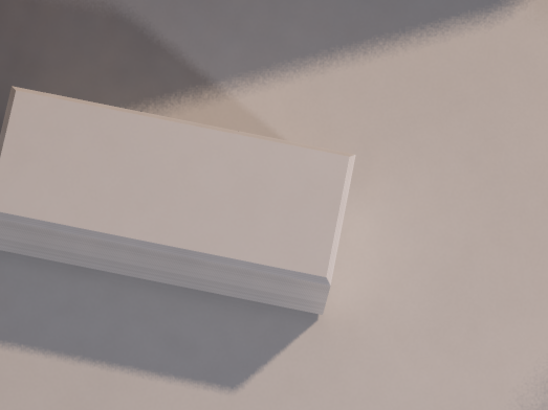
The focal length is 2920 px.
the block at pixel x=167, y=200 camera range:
0.672 m
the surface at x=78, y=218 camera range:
0.669 m
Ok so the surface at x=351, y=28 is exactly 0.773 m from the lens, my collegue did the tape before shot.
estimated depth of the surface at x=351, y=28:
0.773 m
